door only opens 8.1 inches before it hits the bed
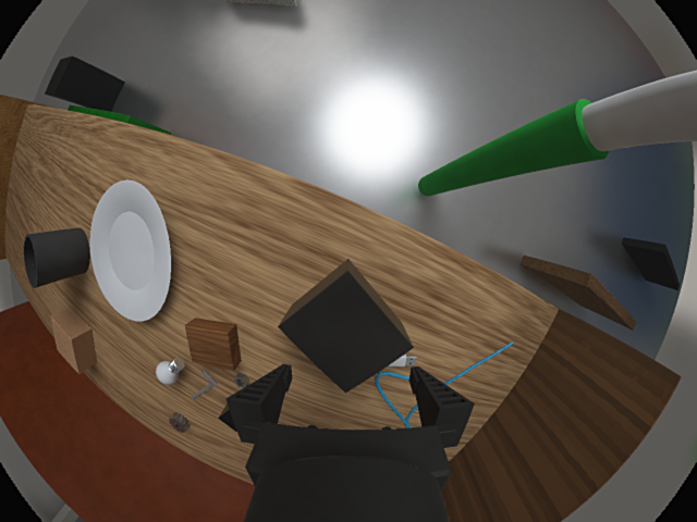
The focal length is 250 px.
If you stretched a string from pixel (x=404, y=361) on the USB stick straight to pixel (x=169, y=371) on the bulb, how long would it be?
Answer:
Close to 11.5 inches.
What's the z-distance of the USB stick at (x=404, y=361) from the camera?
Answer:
Close to 9.9 inches.
